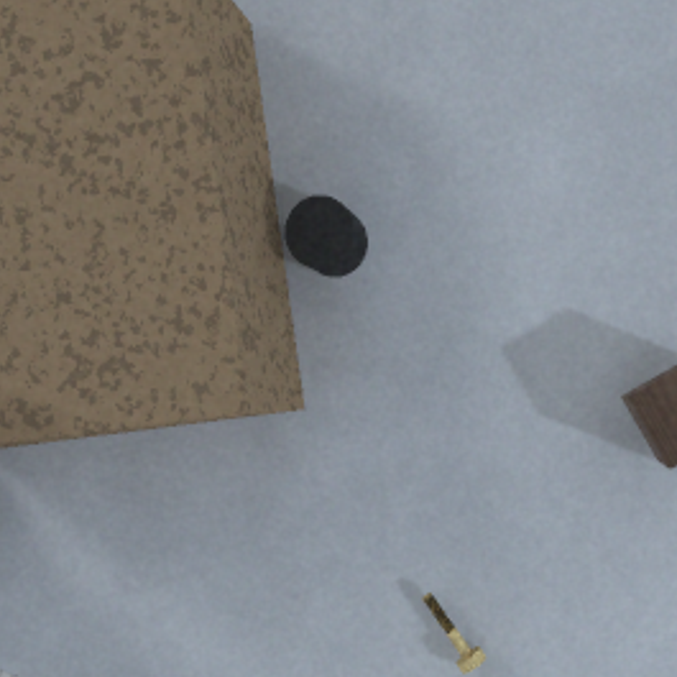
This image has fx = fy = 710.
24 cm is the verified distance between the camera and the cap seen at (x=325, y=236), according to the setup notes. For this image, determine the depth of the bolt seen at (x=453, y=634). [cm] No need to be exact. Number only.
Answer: 23
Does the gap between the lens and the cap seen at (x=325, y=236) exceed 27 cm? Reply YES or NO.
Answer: NO.
